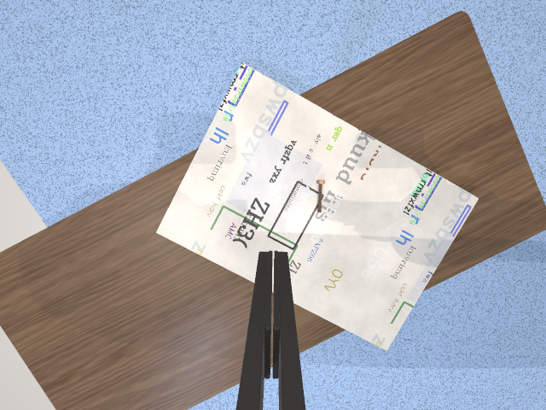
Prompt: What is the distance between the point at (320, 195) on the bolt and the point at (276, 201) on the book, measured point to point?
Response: ~39 millimetres.

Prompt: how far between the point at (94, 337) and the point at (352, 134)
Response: ~321 millimetres.

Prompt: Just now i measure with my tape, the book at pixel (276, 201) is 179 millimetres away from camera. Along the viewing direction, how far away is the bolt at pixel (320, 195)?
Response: ~174 millimetres.

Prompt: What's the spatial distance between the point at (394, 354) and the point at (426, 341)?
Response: ~36 millimetres.

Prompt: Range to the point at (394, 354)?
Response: ~206 millimetres.

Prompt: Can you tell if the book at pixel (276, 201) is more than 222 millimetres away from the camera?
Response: No.

